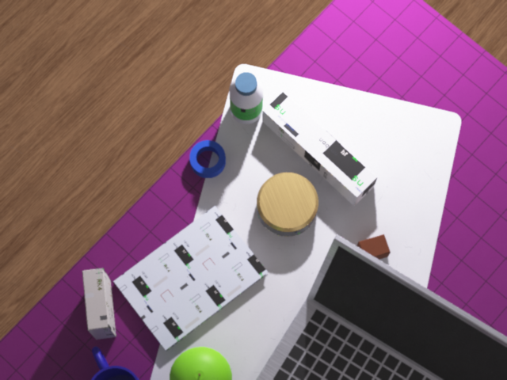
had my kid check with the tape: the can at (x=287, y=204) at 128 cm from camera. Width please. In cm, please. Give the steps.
Depth: about 128.0 cm (from the question)
Endpoints: (257, 204), (318, 204)
Apparent size = 318 - 257 = 61 px
Focal length: about 1090 px
True size = depth * apparent size / focal length = 128.0 * 61 / 1090 = 7.2 cm
